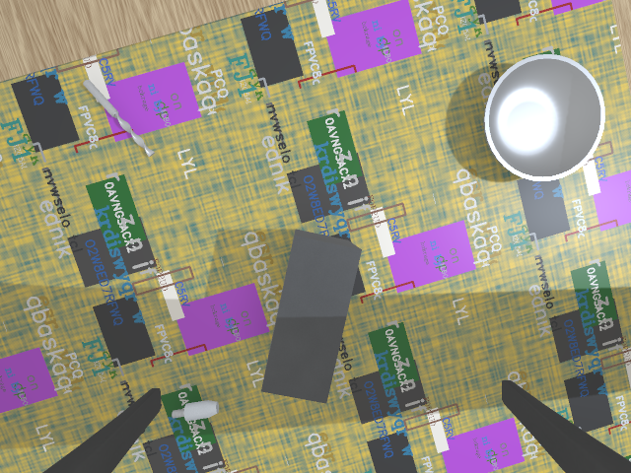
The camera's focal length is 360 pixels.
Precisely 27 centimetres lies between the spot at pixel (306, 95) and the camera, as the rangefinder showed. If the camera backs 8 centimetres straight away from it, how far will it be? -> 35 centimetres
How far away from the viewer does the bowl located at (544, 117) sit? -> roughly 27.6 centimetres
